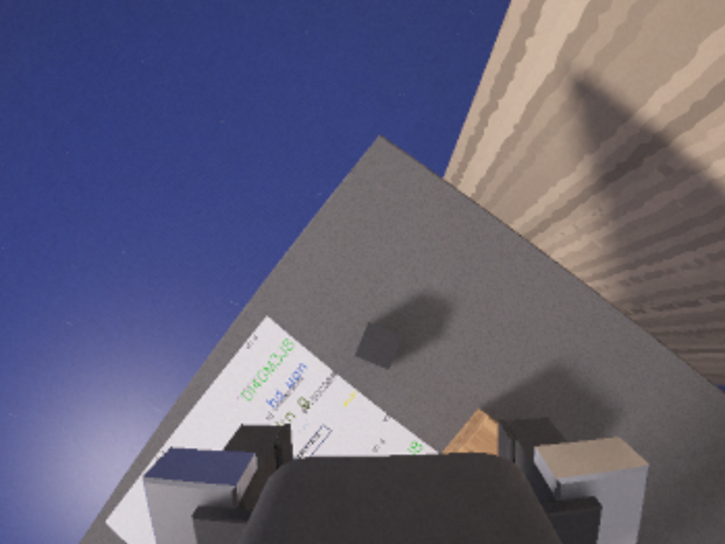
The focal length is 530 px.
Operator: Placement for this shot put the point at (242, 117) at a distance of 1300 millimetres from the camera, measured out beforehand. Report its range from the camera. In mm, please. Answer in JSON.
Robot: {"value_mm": 1300}
